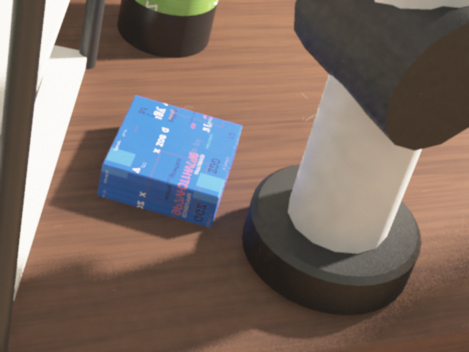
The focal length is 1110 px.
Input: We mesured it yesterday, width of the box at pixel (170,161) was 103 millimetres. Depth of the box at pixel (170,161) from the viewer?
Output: Around 948 millimetres
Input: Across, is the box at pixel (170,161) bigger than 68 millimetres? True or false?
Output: True
